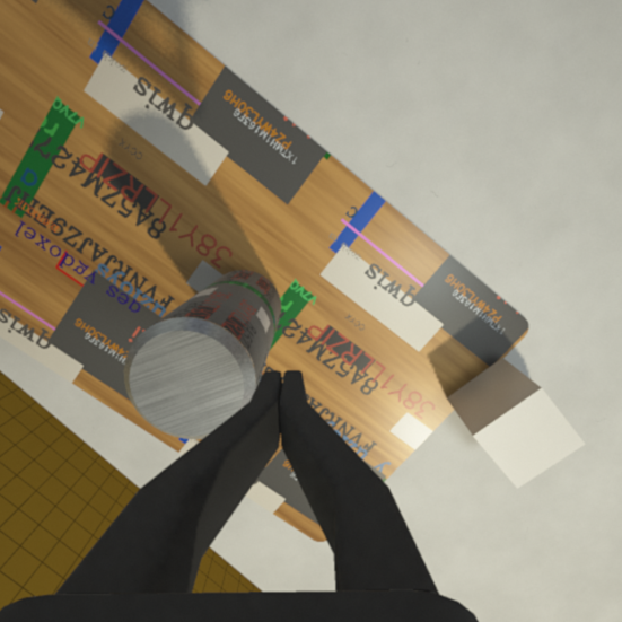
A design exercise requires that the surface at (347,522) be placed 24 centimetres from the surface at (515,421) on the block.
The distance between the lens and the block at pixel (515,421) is 25 centimetres.
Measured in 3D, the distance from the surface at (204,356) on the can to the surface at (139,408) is 4 centimetres.
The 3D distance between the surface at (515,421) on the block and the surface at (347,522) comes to 22 centimetres.
